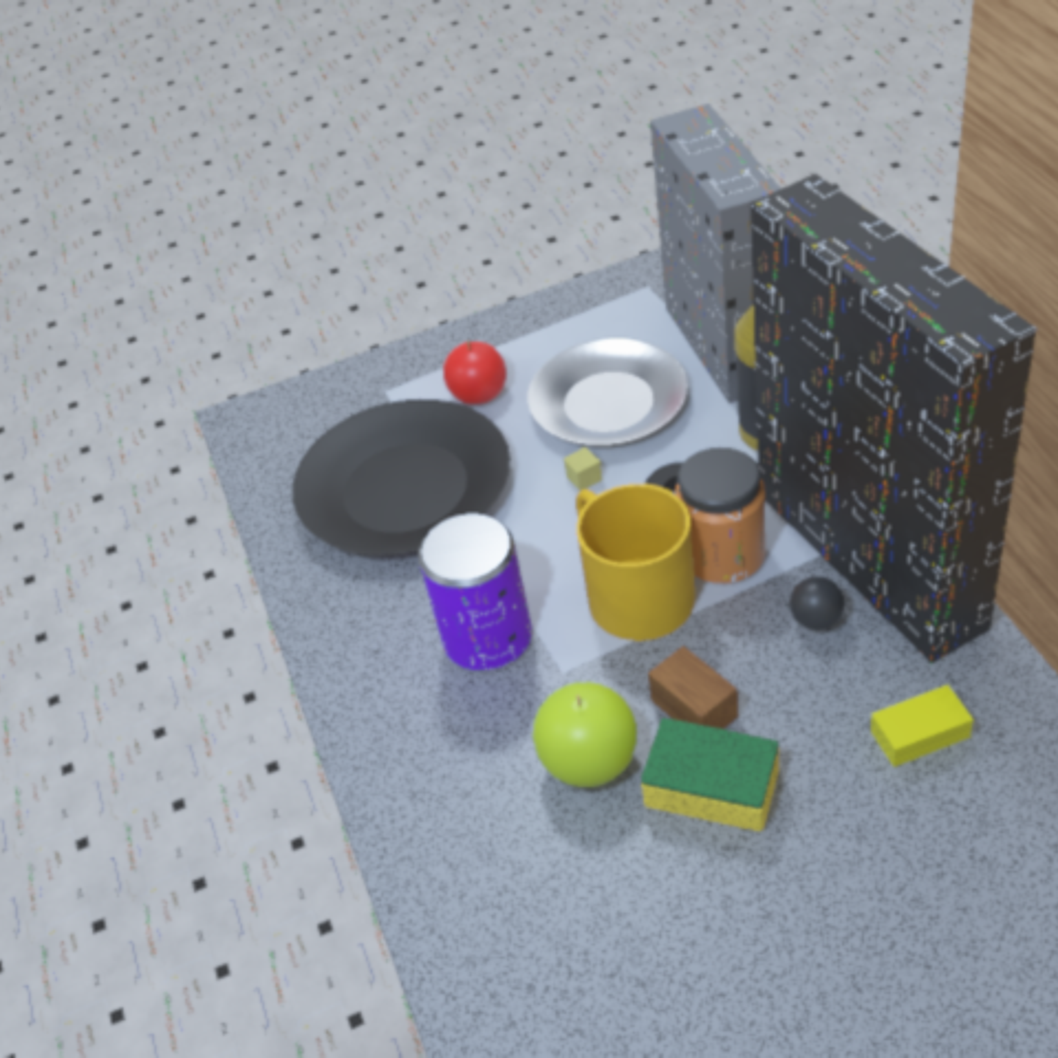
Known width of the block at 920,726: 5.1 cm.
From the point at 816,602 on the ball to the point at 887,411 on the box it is 23.8 cm.
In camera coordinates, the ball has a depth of 144.1 cm.
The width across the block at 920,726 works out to 5.1 cm.
